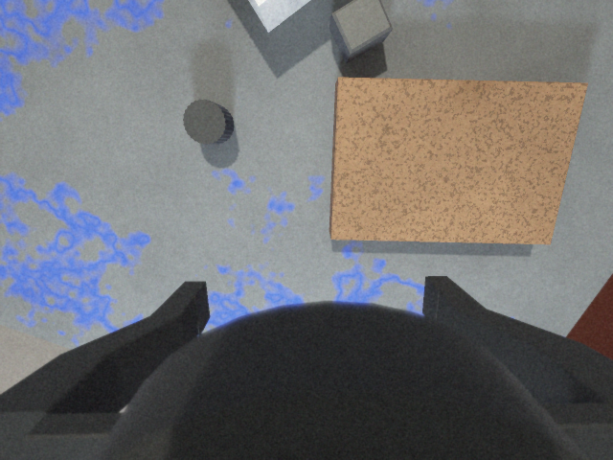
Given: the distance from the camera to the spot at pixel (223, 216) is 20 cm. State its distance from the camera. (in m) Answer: 0.2
